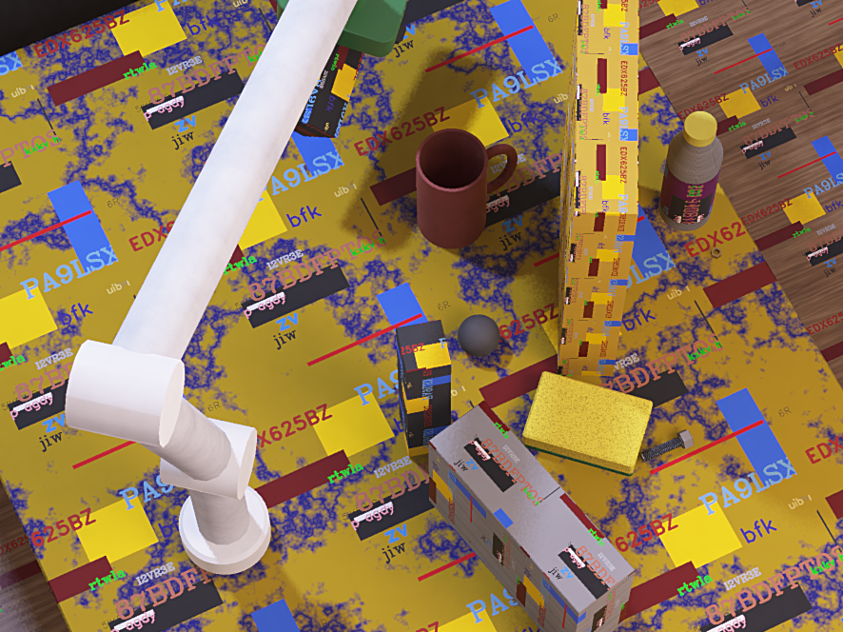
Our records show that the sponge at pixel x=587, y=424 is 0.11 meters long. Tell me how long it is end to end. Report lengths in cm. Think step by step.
Real size = 11.0 cm, as given
So the length is 11.0 cm.
